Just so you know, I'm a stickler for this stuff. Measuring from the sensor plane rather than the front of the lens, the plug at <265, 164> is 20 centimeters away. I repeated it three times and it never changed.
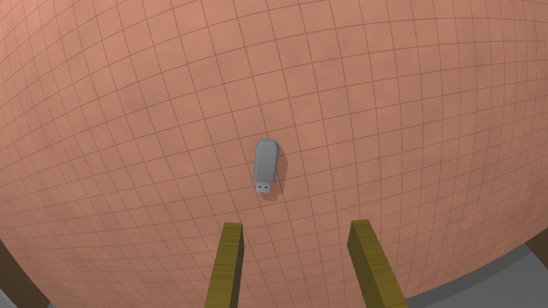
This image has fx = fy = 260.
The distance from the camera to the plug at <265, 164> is 20 centimeters.
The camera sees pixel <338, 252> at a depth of 25 centimeters.
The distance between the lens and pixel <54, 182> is 21 centimeters.
